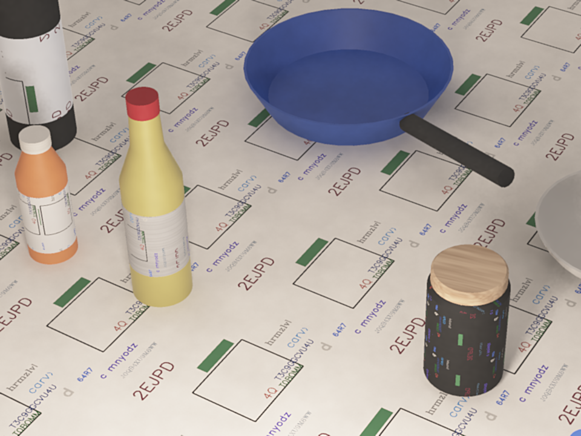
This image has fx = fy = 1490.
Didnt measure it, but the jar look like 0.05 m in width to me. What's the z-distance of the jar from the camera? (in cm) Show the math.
Real size ≈ 7.2 cm
Endpoints: (425, 318), (507, 322)
Size in the image = √((507 - 425)² + (322 - 318)²) = 82 px
Distance from the camera = focal length · real size / size in the image = 1490 · 7.2 / 82 = 130.8 cm
